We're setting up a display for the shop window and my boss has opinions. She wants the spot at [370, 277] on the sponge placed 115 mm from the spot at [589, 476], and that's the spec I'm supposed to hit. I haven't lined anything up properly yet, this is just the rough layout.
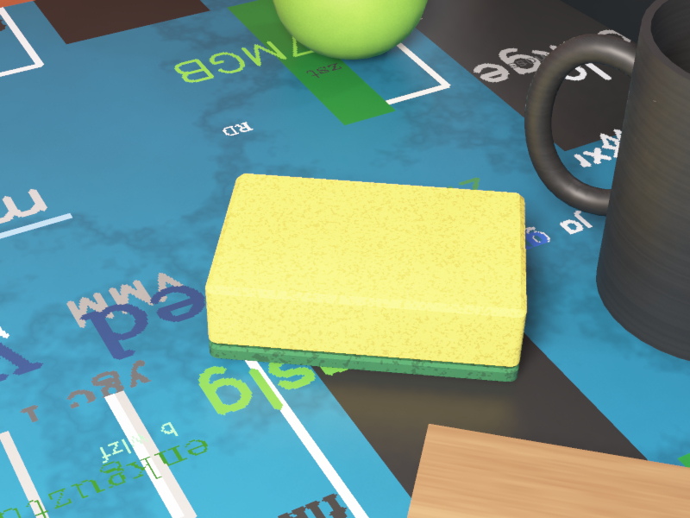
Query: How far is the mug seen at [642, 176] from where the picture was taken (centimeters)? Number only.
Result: 41.7
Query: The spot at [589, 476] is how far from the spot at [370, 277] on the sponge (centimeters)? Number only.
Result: 10.4
